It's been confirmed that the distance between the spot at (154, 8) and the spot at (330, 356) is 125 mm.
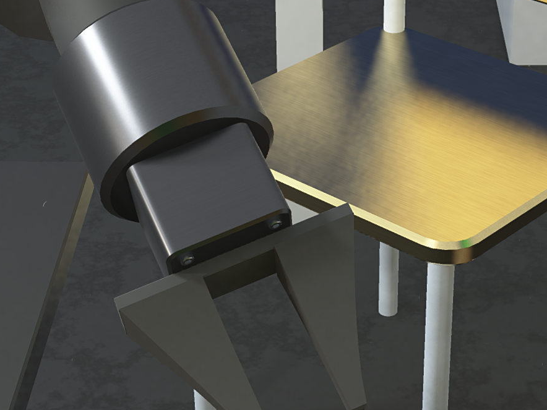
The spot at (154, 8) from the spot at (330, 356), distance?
125 mm
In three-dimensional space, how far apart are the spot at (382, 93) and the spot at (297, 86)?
91 mm
